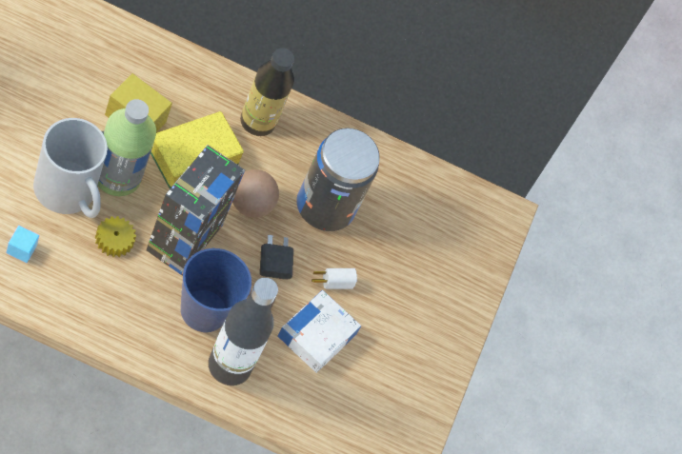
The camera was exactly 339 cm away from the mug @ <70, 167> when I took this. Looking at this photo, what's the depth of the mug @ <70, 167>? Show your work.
Depth ≈ 339.0 cm, as given
There's nothing to calculate: the depth is 339.0 cm.
